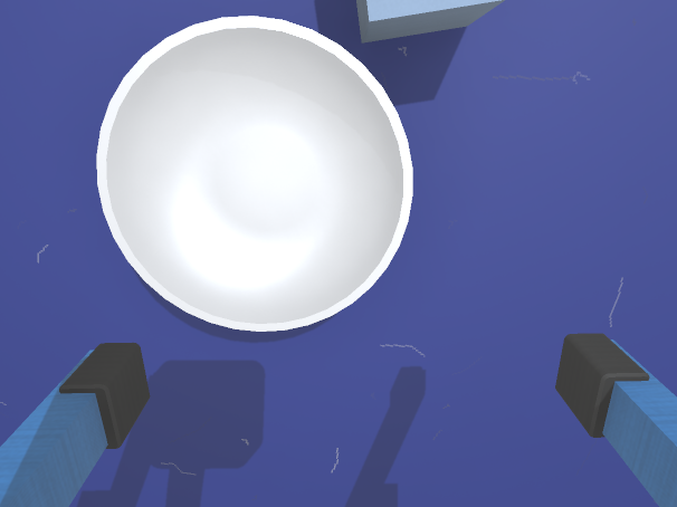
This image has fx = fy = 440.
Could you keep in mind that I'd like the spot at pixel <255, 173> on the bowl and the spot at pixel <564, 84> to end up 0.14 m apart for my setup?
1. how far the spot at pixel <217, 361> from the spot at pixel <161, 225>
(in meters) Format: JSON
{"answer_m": 0.065}
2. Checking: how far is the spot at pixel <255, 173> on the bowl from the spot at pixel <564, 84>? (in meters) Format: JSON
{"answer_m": 0.116}
